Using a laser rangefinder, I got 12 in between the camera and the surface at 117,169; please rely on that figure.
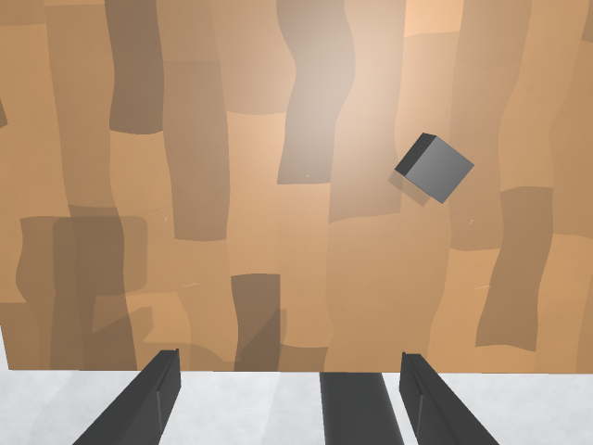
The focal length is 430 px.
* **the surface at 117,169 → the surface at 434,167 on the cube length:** 8.5 in
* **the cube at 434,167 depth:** 10.8 in
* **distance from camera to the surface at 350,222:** 12.4 in
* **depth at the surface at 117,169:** 12 in
